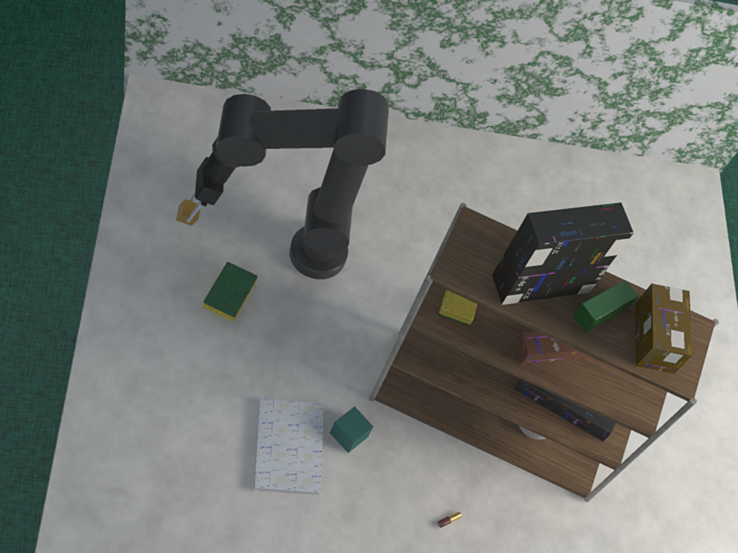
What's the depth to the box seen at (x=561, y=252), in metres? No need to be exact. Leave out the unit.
1.8
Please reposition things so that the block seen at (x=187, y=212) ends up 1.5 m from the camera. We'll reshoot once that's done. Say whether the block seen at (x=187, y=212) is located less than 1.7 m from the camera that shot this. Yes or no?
no
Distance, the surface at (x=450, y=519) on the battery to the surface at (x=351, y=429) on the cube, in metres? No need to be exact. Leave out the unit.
0.3
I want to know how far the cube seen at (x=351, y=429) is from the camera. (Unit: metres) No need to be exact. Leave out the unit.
2.3
